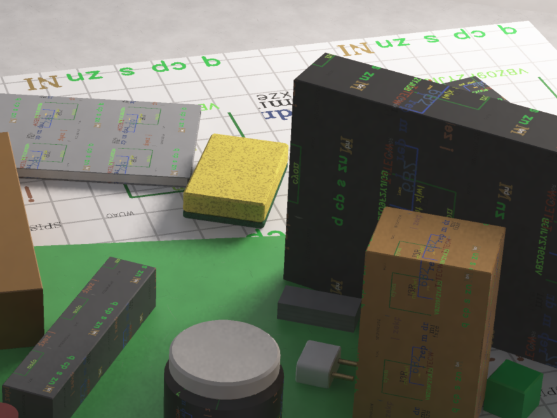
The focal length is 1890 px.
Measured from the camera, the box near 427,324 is 1.37 meters away.
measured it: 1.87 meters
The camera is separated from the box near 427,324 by 1.87 meters.
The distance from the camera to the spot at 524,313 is 2.04 meters.
